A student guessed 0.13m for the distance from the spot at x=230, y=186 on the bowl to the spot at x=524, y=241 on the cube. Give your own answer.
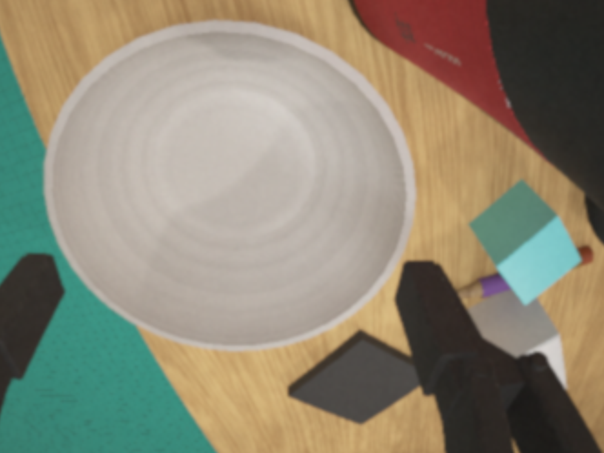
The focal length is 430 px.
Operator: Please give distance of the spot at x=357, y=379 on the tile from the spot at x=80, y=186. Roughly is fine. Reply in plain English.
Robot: The straight-line distance between the spot at x=357, y=379 on the tile and the spot at x=80, y=186 is 0.18m.
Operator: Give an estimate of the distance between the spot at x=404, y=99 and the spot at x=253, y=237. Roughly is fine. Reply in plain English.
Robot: A straight line from the spot at x=404, y=99 to the spot at x=253, y=237 would be 0.08m long.
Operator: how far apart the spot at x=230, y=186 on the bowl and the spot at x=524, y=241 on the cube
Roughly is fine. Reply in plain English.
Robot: The 3D distance between the spot at x=230, y=186 on the bowl and the spot at x=524, y=241 on the cube comes to 0.12m.
